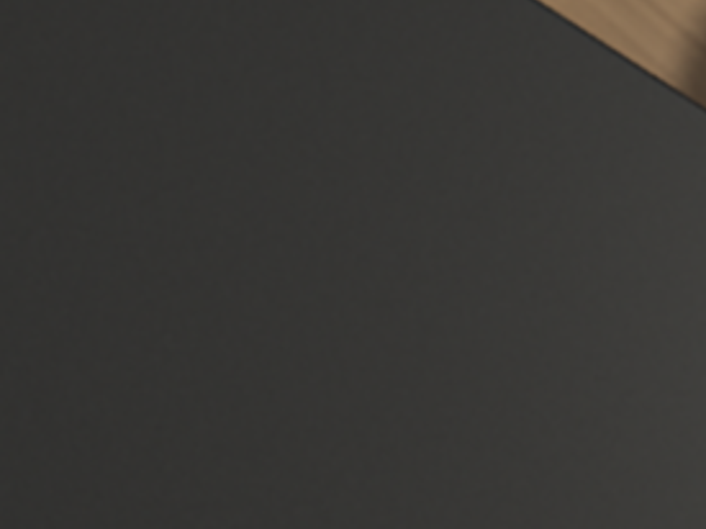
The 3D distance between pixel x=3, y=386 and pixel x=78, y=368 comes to 1 cm.
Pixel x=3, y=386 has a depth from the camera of 53 cm.
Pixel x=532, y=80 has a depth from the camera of 53 cm.
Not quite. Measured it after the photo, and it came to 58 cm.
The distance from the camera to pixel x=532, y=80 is 58 cm.
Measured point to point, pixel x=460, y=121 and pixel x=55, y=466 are 9 cm apart.
